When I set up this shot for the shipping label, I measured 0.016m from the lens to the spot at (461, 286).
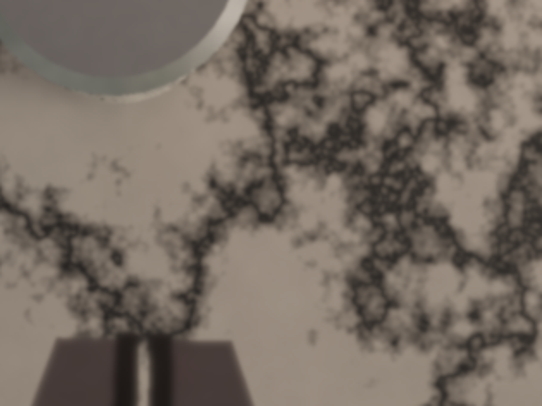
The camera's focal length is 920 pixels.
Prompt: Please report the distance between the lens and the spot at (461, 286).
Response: Roughly 0.351m. The 0.016m figure must have the wrong number or unit.

